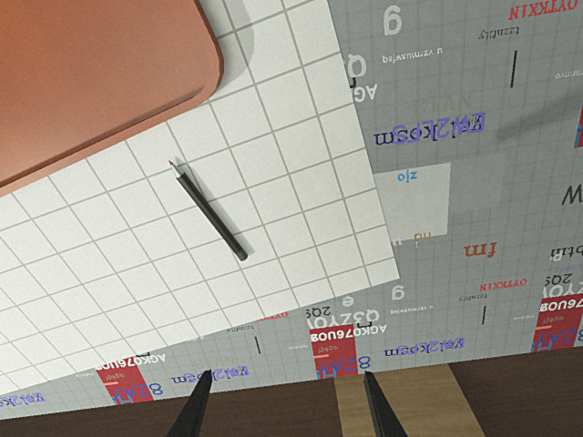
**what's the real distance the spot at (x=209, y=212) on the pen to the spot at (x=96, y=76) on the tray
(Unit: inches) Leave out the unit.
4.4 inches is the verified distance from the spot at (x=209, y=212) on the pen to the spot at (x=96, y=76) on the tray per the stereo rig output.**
4.4

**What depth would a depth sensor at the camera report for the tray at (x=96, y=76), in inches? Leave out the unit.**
8.7

